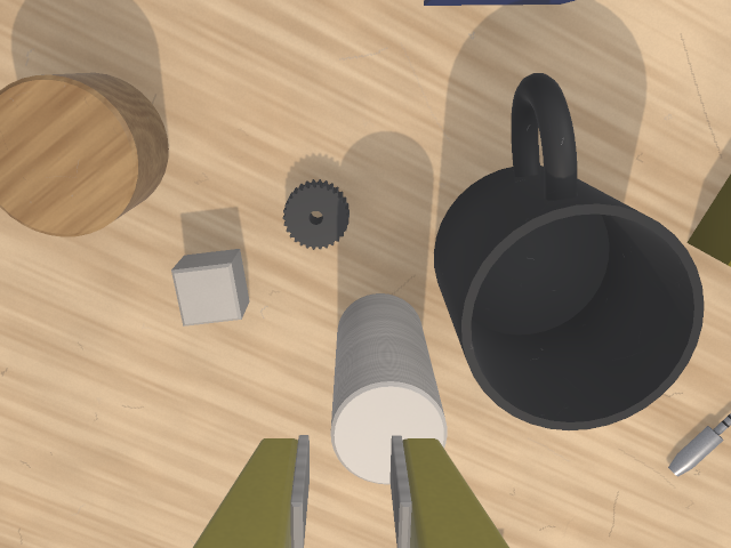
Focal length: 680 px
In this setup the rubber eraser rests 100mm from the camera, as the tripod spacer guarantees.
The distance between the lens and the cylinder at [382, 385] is 207mm.
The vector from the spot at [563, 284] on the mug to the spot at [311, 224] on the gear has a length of 107mm.
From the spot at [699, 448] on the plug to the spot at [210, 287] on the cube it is 223mm.
